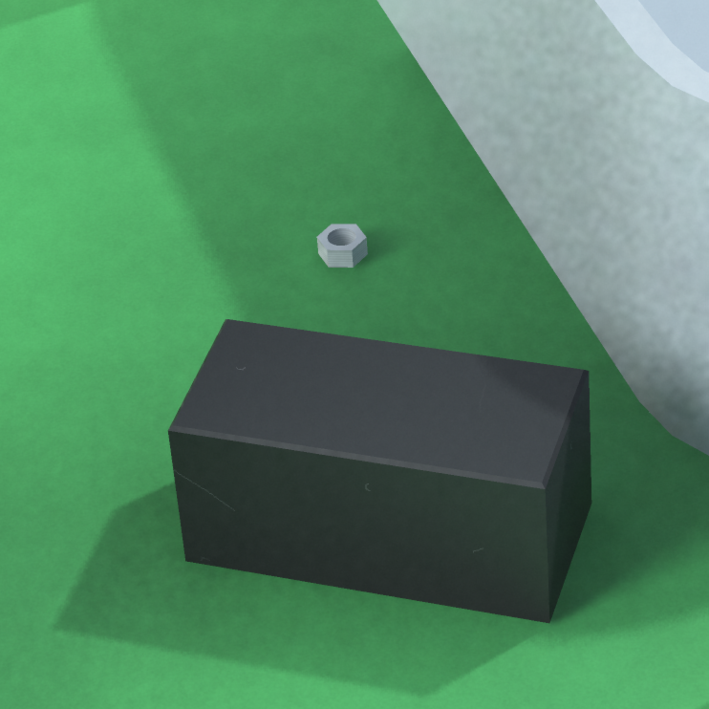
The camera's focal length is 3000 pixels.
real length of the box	8.5 cm
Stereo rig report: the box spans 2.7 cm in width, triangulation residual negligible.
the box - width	2.7 cm
